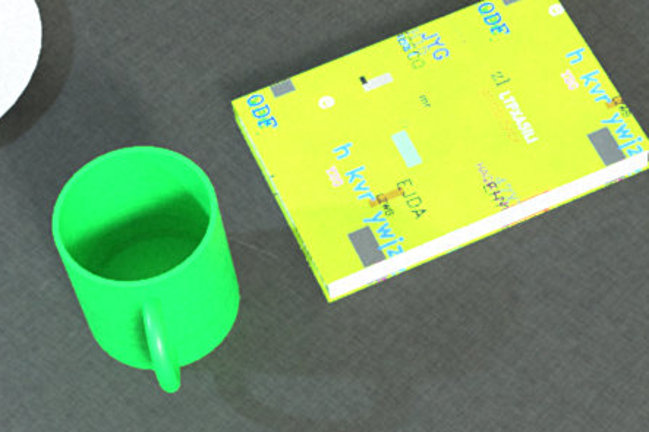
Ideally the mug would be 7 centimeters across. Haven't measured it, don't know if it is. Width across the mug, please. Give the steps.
Depth ≈ 100.3 cm
Endpoints: (78, 298), (224, 238)
Apparent size = √((224 − 78)² + (298 − 238)²) = 158 px
Focal length ≈ 1880 px
Actual size = depth × apparent size / focal length = 100.3 × 158 / 1880 = 8.4 cm
